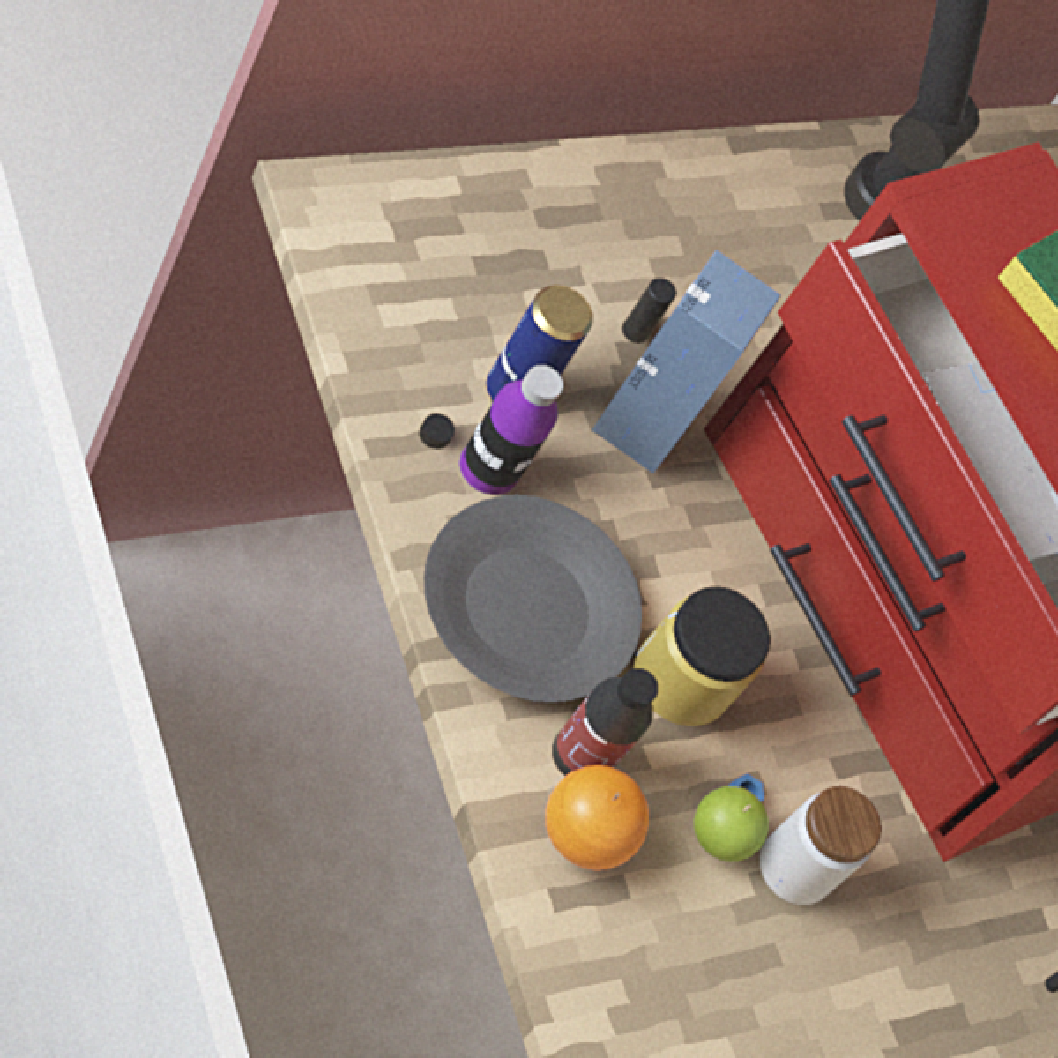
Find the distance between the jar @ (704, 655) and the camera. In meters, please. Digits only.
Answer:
2.21
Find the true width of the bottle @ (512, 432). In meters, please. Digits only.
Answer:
0.05
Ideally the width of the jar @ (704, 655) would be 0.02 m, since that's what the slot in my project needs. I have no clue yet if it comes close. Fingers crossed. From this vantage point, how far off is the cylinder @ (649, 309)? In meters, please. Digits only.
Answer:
2.41
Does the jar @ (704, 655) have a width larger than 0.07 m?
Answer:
Yes
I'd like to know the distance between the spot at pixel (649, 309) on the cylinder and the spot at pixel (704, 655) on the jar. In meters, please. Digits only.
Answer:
0.36
